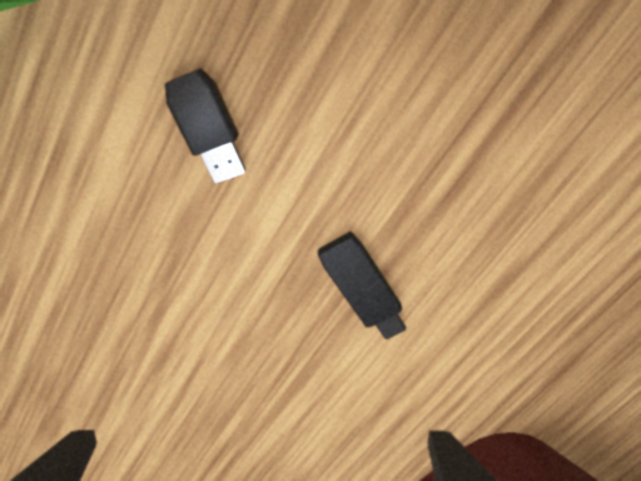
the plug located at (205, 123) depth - 170 mm
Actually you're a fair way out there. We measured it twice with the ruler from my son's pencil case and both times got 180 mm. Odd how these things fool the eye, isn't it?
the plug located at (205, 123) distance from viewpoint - 180 mm
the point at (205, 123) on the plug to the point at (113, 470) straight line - 205 mm
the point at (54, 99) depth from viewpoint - 184 mm
